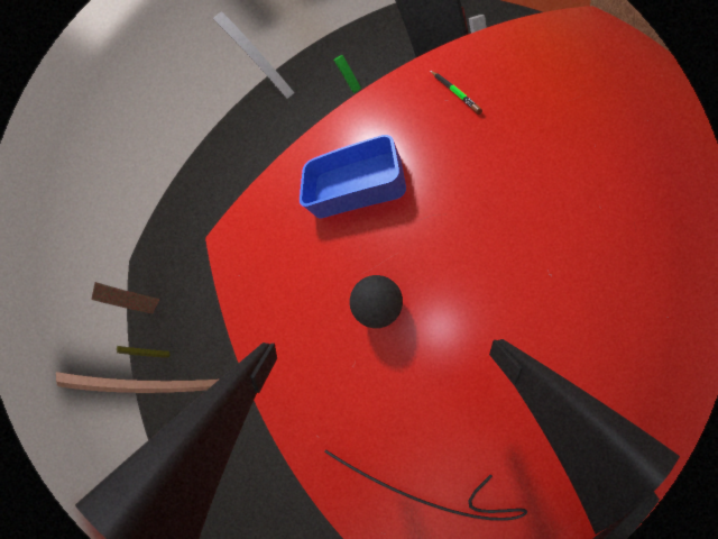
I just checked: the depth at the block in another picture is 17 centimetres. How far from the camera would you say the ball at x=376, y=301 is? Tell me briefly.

17.8 centimetres from the camera.

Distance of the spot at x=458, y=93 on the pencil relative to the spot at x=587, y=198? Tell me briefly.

roughly 21.3 centimetres

